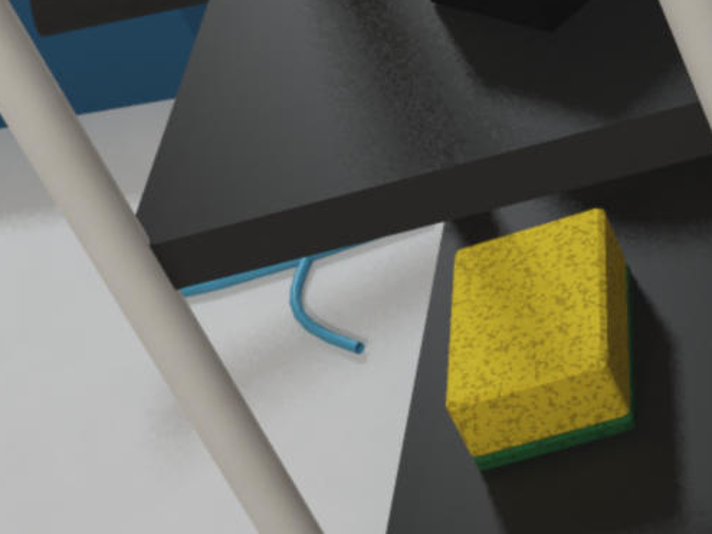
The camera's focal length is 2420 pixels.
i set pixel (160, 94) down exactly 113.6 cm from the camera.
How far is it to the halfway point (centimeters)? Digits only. 56.8
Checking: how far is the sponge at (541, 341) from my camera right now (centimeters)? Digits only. 79.6
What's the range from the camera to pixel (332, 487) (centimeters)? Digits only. 86.1
